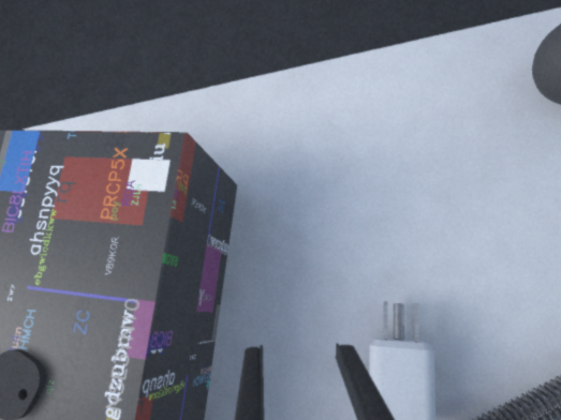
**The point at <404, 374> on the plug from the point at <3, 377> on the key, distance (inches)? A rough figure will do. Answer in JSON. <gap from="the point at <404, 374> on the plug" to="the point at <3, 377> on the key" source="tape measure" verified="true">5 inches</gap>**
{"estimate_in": 5}

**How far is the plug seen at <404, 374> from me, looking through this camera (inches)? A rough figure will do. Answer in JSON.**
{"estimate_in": 5}

